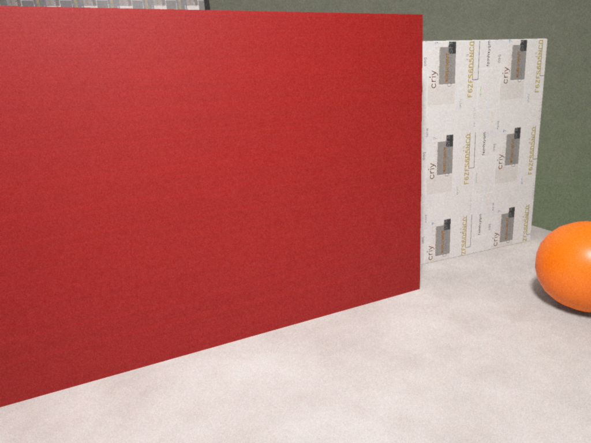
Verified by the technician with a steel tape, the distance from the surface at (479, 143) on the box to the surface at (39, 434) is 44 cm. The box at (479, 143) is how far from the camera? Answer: 42.5 cm.
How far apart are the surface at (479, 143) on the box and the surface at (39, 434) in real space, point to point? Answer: 44 cm.
